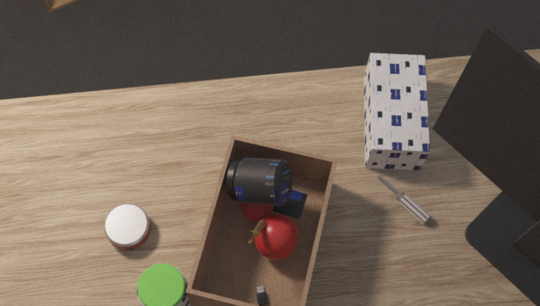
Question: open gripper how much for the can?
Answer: 82 millimetres

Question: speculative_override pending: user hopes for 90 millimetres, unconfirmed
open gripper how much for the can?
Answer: 82 millimetres

